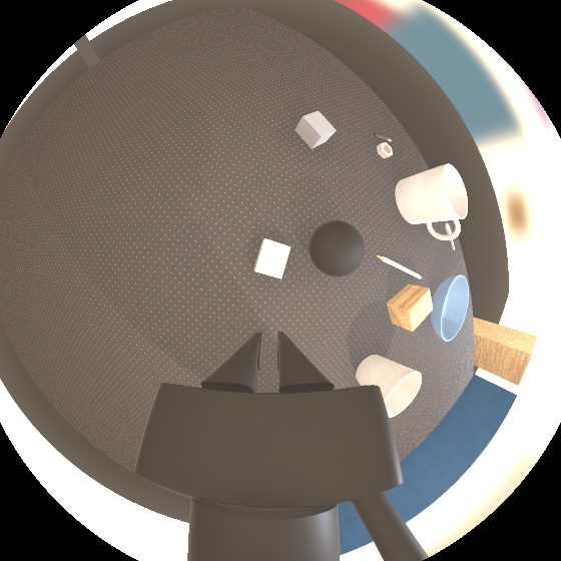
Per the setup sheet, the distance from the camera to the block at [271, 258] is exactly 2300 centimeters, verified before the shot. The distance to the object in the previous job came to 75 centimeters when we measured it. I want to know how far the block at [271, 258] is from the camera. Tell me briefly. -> It looks closer to 22.2 centimeters, so I'd double-check that 2300 centimeters.
